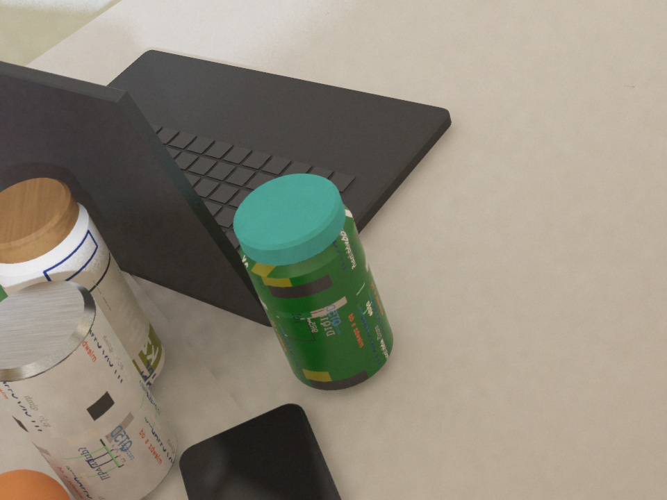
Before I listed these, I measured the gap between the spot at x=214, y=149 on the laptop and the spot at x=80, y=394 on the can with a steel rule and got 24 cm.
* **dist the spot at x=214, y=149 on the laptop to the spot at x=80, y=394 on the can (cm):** 24
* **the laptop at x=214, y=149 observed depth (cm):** 62.4
